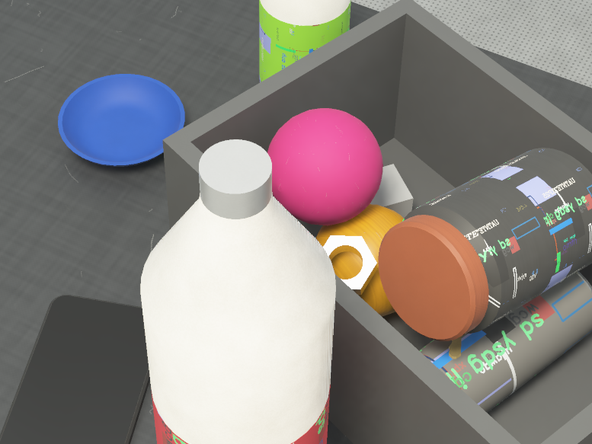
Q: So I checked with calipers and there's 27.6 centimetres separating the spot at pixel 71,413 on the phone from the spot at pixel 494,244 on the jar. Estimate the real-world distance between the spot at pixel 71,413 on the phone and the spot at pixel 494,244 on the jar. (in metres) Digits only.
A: 0.276
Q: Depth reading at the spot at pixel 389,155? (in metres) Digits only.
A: 1.011
